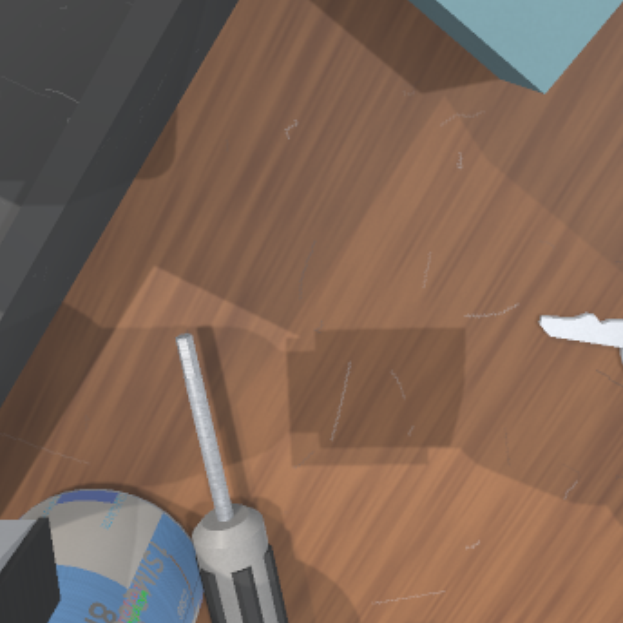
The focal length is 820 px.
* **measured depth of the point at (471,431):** 8.2 inches
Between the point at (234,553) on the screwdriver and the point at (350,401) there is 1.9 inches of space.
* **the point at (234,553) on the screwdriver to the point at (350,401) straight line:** 1.9 inches
